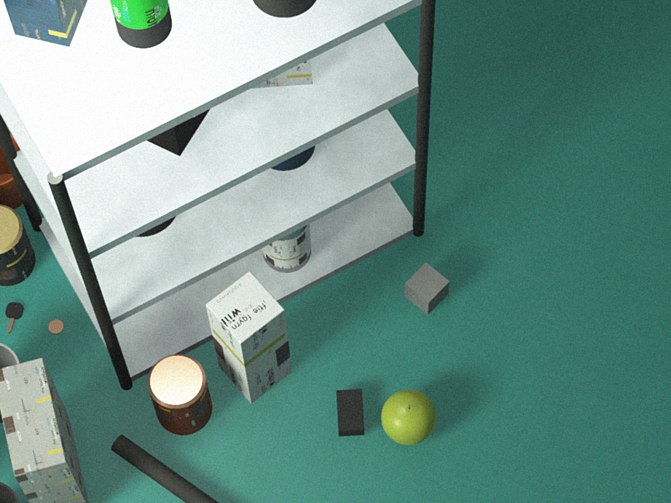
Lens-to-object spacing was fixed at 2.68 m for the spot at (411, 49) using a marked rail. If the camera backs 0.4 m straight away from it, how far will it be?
3.08 m.
